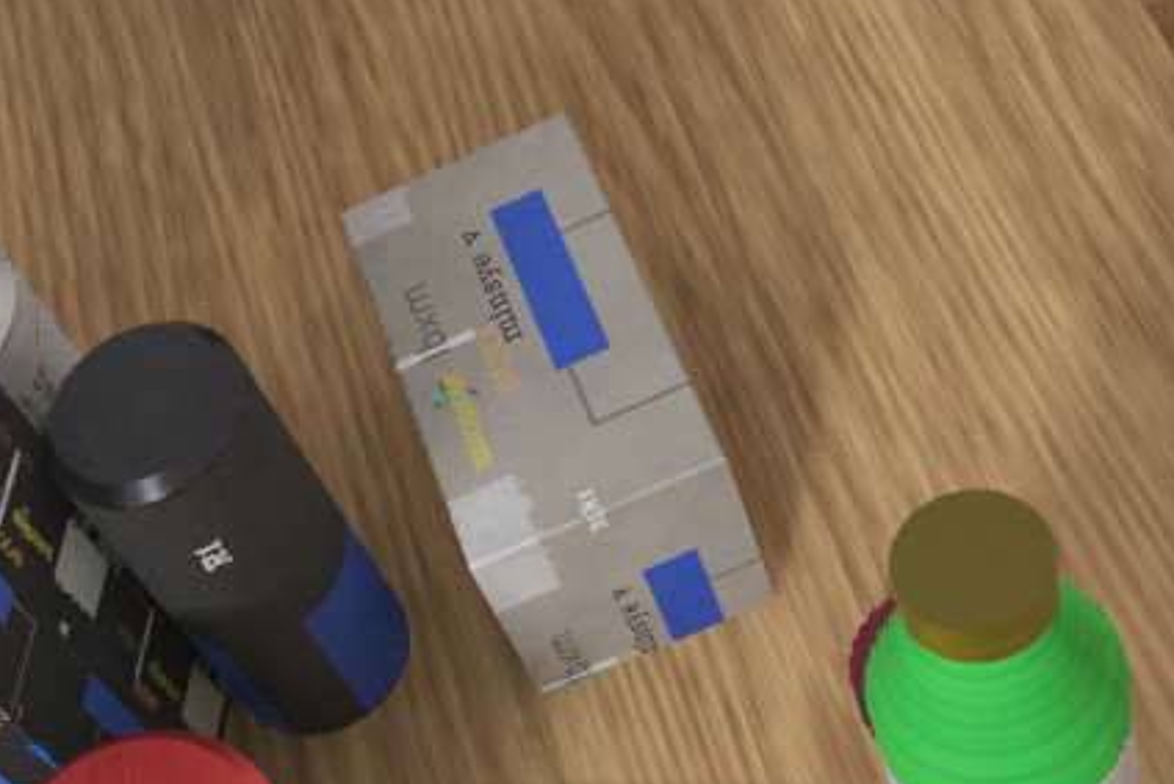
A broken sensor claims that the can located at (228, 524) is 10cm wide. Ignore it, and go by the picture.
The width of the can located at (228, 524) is 5cm.
